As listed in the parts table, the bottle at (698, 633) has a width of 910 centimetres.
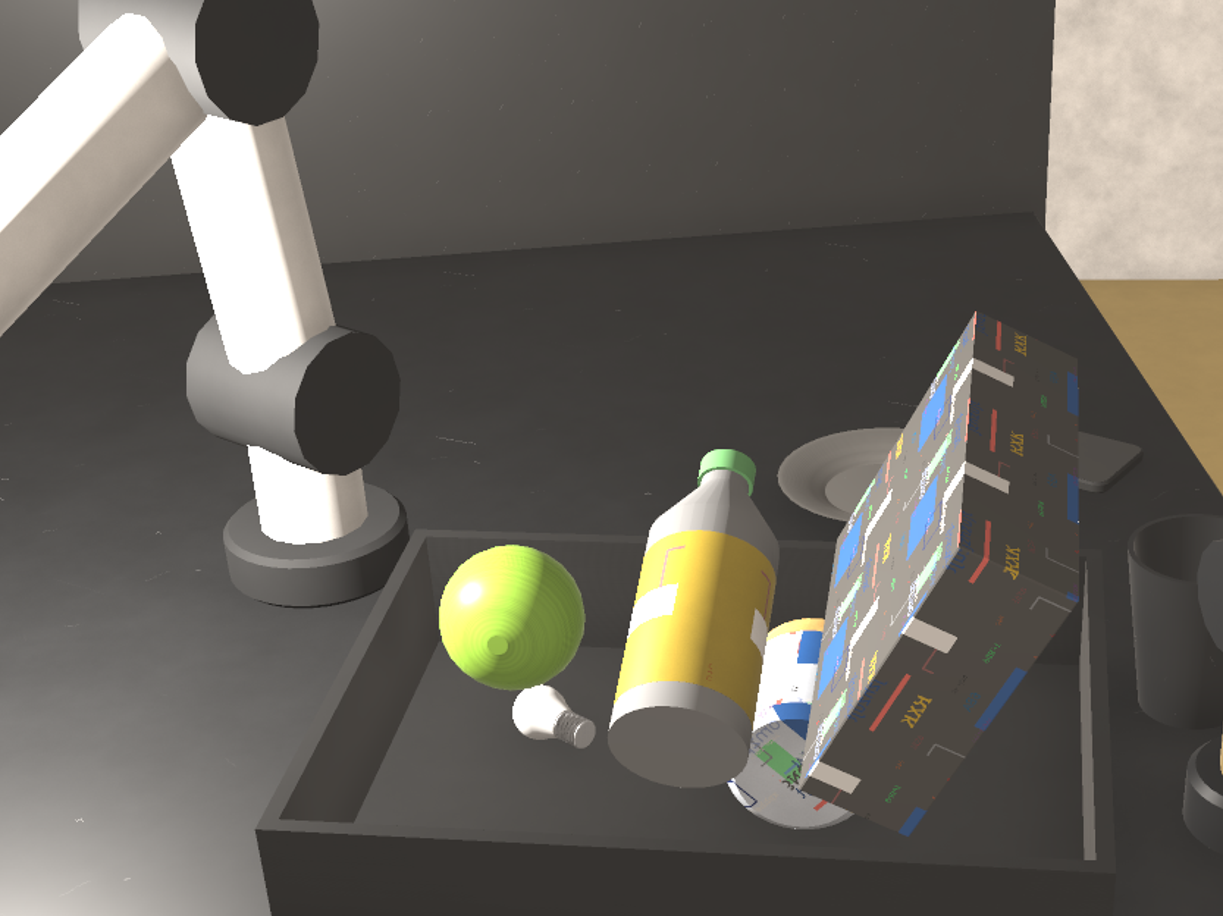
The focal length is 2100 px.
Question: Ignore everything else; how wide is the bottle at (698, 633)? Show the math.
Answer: 910 centimetres can't be right, so I'll go by the picture.
Depth ≈ 105.2 cm
Endpoints: (635, 606), (768, 628)
Size in the image = √((768 − 635)² + (628 − 606)²) = 135 px
Real size = depth × size in the image ÷ focal length = 105.2 × 135 ÷ 2100 = 6.8 cm
